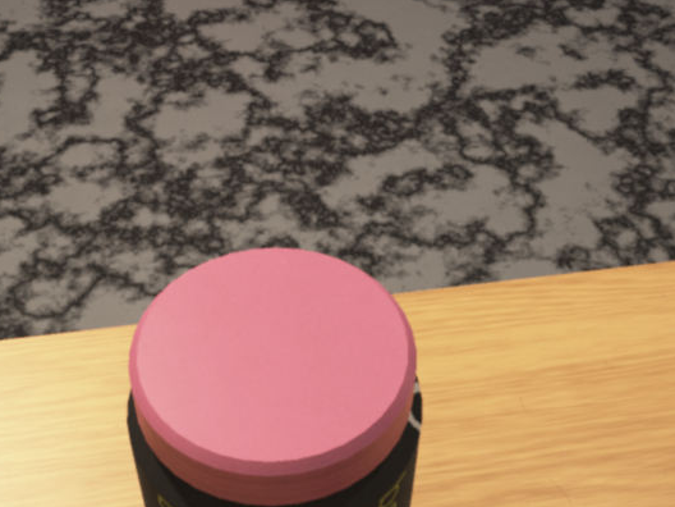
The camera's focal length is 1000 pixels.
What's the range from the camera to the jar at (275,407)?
The distance from the camera to the jar at (275,407) is 20.2 centimeters.
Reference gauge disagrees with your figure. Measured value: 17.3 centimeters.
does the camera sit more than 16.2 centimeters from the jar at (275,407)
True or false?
true
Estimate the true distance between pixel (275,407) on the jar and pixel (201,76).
The Euclidean distance from pixel (275,407) on the jar to pixel (201,76) measures 113.9 centimeters.
